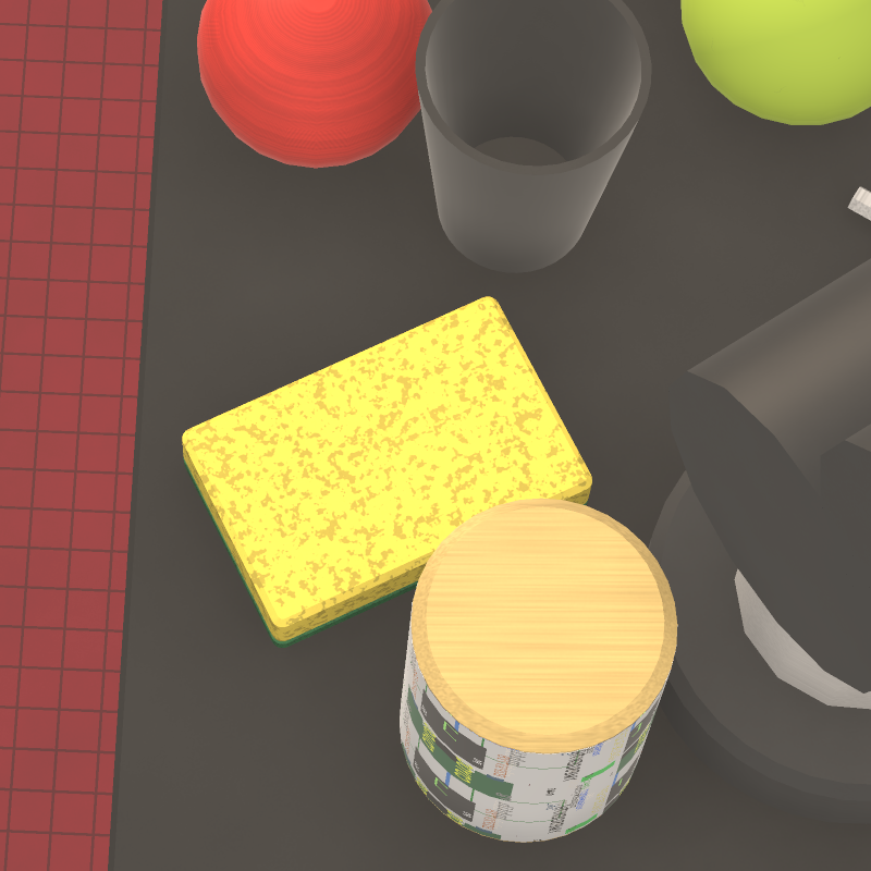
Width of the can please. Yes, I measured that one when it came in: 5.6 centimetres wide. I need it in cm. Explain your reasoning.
True size: about 5.6 cm (as stated)
There's nothing to calculate: the width is 5.6 cm.
